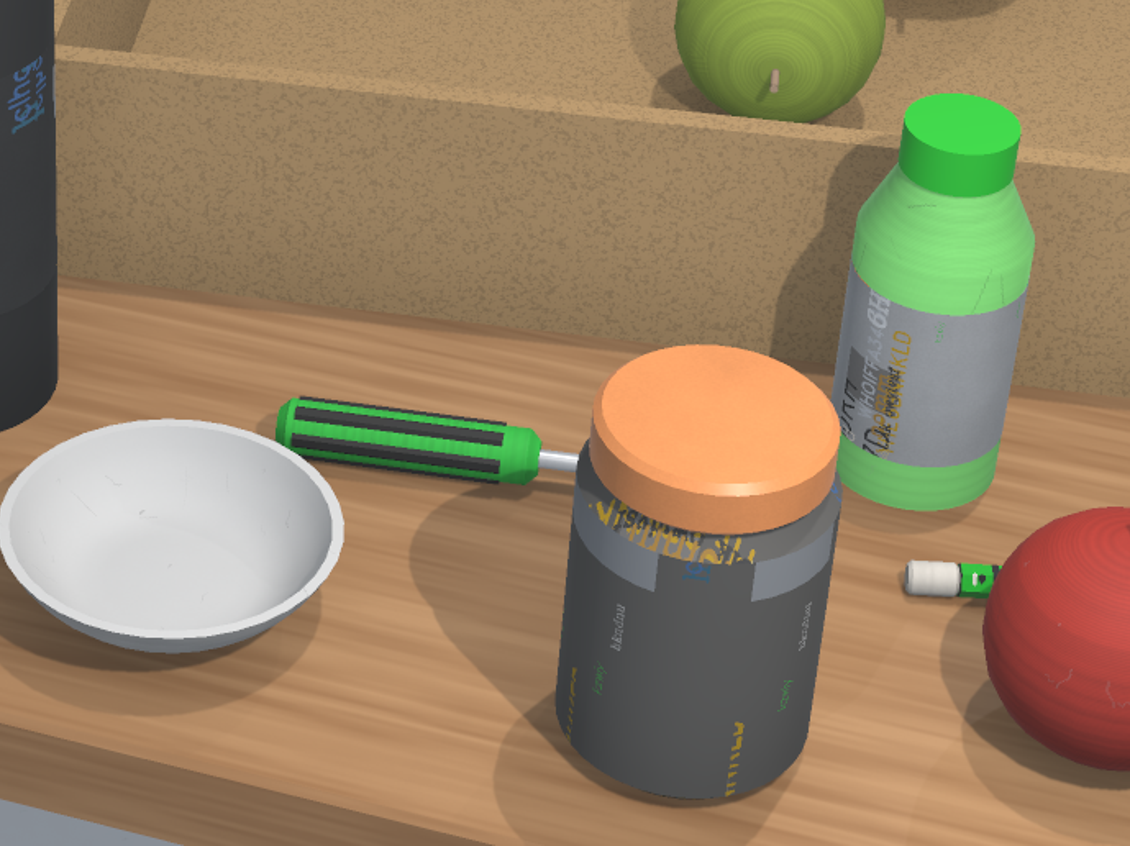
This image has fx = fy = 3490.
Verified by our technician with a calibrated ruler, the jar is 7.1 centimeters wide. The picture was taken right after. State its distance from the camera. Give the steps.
Real size ≈ 7.1 cm (from the question)
Endpoints: (568, 557), (828, 586)
Apparent size = sqrt((828 - 568)^2 + (586 - 557)^2) = 262 px
Distance = focal length * real size / apparent size = 3490 * 7.1 / 262 = 94.6 cm
